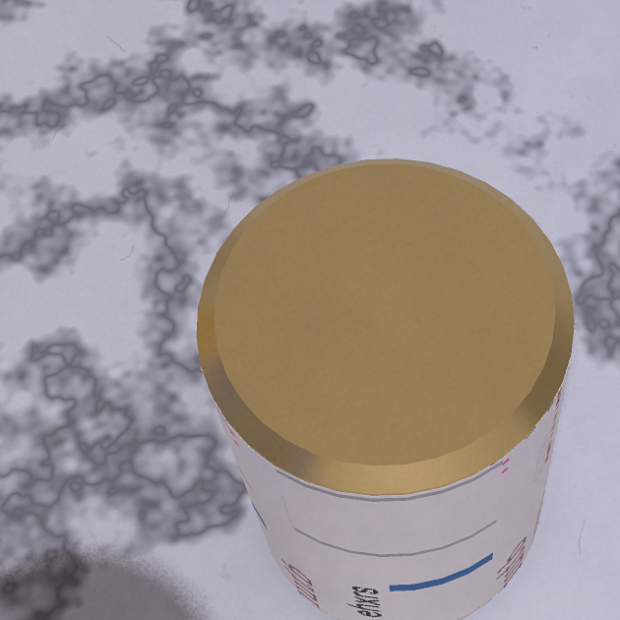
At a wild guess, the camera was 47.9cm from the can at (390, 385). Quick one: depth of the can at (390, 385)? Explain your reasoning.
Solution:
Real size ≈ 7.1 cm
Endpoints: (233, 454), (574, 323)
Apparent size = √((574 - 233)² + (454 - 323)²) = 365 px
Focal length ≈ 1330 px
Depth = focal length · real size / apparent size = 1330 · 7.1 / 365 = 25.9 cm
